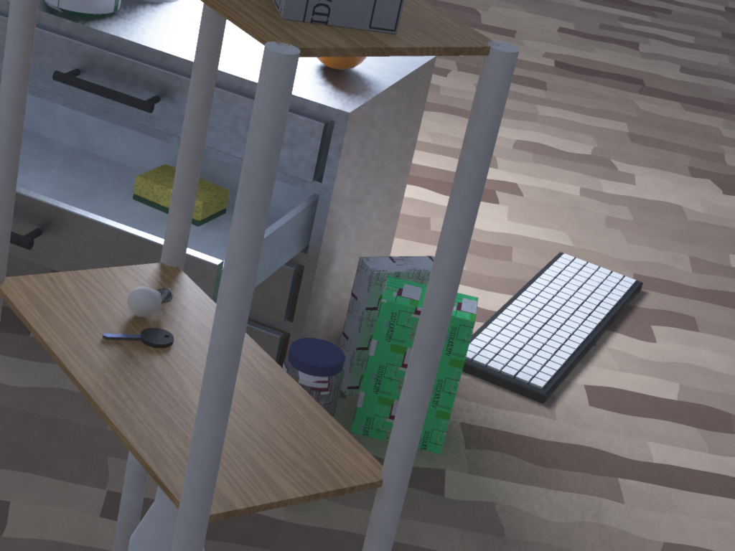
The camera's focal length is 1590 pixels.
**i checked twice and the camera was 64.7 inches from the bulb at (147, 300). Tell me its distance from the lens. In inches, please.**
64.7 inches

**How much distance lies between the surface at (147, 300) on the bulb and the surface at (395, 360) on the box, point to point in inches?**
29.2 inches

